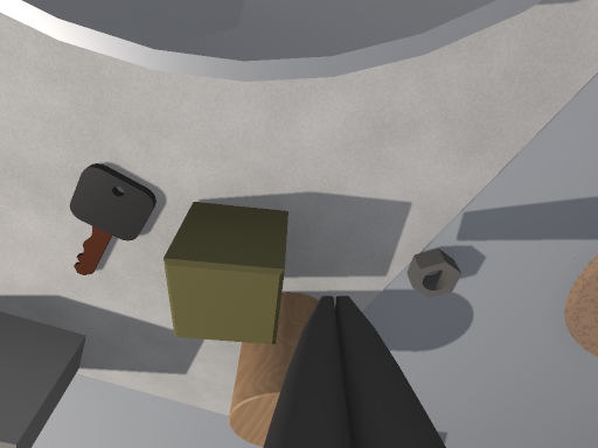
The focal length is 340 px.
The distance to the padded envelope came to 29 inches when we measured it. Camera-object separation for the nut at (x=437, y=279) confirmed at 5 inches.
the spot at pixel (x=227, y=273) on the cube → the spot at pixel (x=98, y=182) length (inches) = 2
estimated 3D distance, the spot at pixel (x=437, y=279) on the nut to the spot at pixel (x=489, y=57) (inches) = 3
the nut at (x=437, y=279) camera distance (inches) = 5
